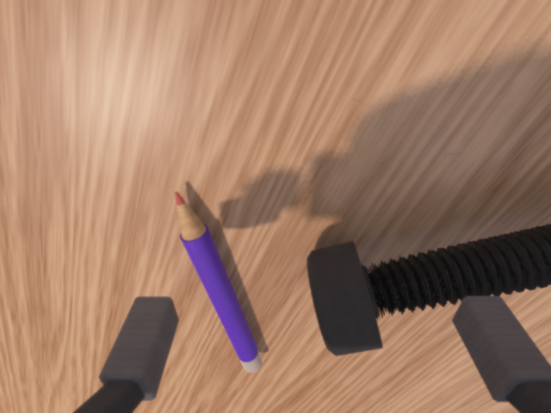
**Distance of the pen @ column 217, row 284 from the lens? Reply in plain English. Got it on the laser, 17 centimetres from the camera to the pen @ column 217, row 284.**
You said it's 17 centimetres.

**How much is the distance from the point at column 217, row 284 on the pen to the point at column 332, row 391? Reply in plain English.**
Straight line: 17 centimetres.

